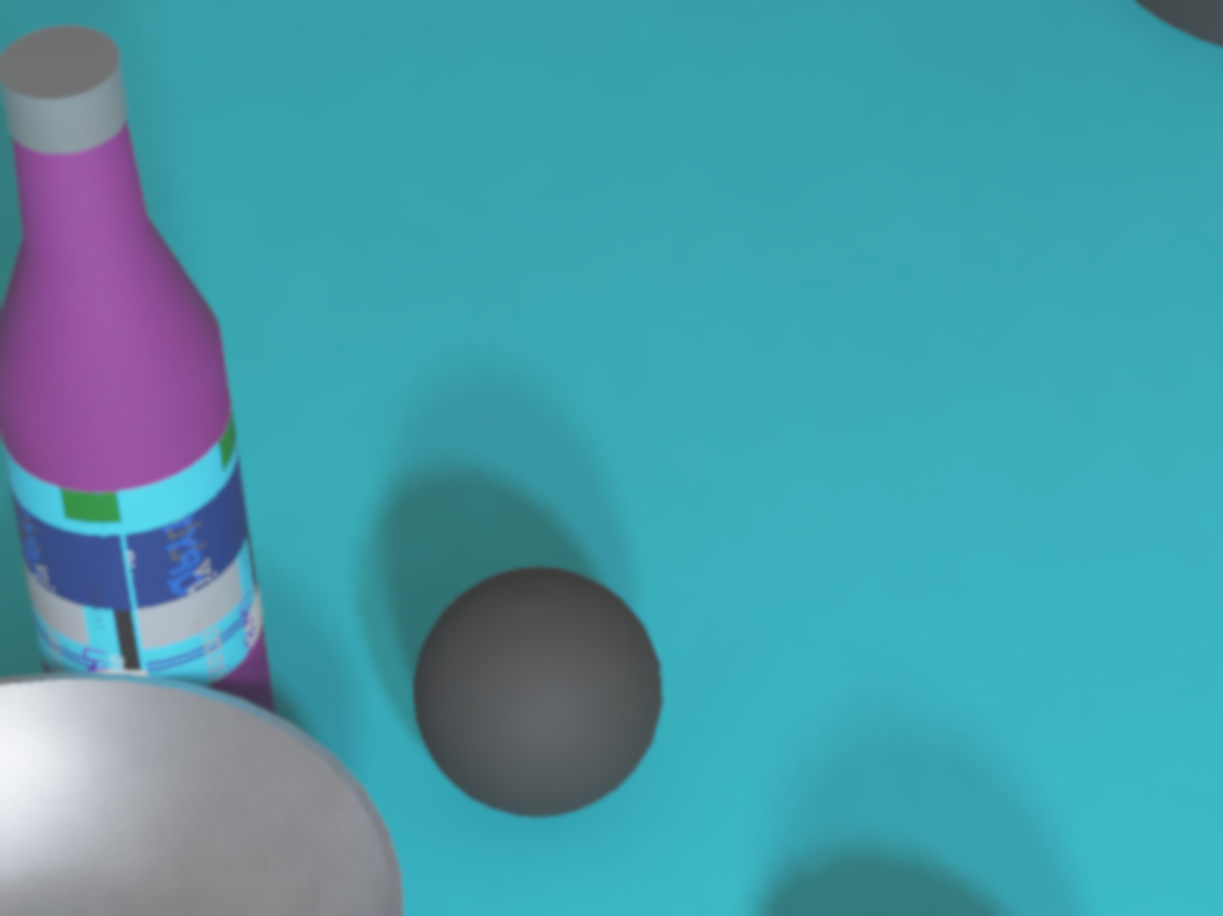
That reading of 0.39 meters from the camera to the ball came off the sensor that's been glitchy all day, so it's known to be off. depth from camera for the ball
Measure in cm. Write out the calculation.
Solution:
Actual span ~ 6.6 cm
Opposite edges: (449, 780), (626, 604)
Span in pixels = sqrt((626 - 449)**2 + (780 - 604)**2) = 250 px
Focal length ~ 5270 px
Depth = focal length * actual span / span in pixels = 5270 * 6.6 / 250 = 139.1 cm
